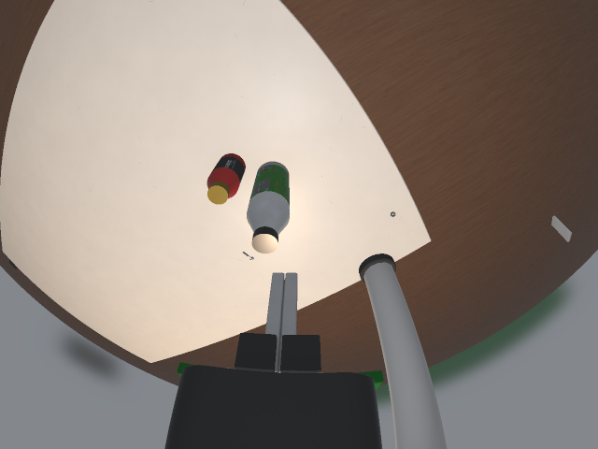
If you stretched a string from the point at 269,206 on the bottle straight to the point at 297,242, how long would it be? 22.3 centimetres
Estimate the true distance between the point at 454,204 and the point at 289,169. 143 centimetres
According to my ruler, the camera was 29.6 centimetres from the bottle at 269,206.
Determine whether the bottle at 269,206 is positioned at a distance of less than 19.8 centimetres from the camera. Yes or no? no
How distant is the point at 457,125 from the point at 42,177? 172.5 centimetres
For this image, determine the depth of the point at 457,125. 108.3 centimetres
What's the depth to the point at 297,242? 50.8 centimetres
